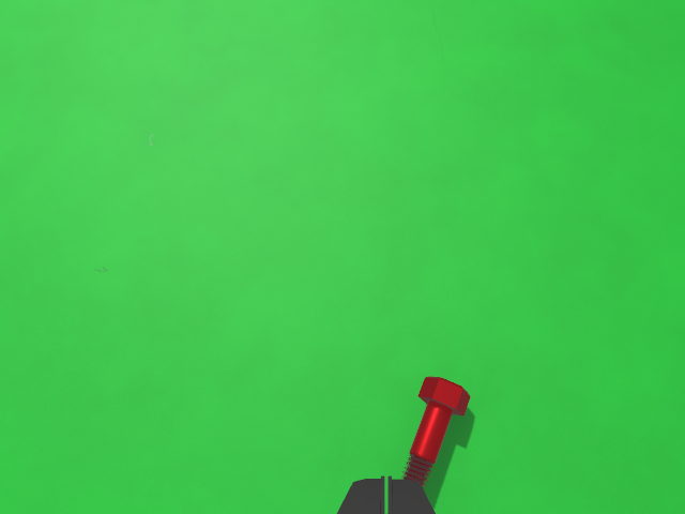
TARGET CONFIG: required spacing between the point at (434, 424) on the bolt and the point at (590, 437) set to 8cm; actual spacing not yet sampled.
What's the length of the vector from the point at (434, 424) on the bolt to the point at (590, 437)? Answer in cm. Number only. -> 7
